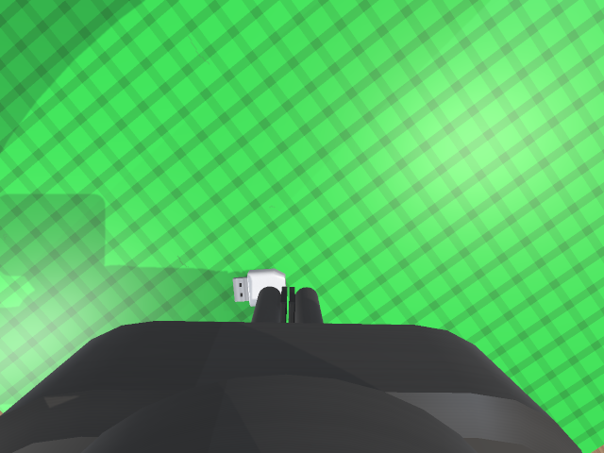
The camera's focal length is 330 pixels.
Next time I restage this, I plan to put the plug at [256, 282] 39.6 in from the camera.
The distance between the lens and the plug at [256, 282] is 7.5 in.
